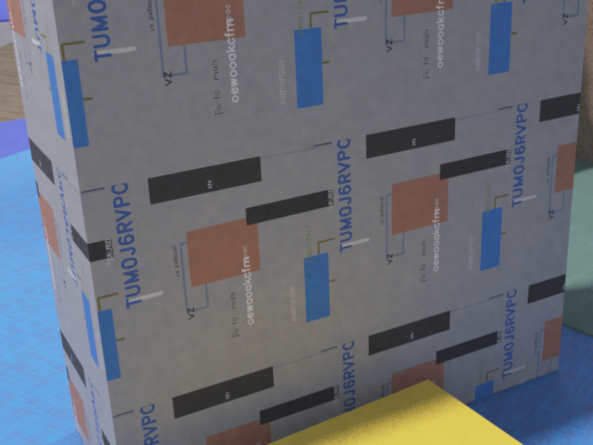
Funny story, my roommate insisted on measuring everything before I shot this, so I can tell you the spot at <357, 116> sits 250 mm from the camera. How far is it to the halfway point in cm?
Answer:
12.5 cm
